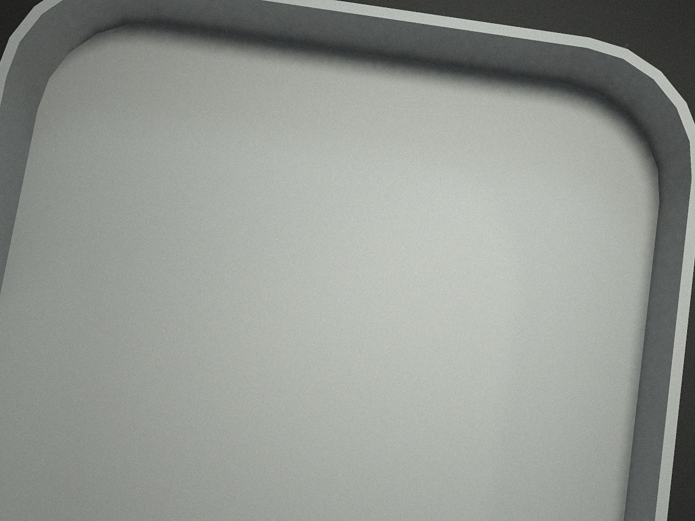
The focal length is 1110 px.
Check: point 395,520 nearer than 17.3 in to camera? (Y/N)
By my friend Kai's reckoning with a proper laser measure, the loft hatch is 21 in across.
Y
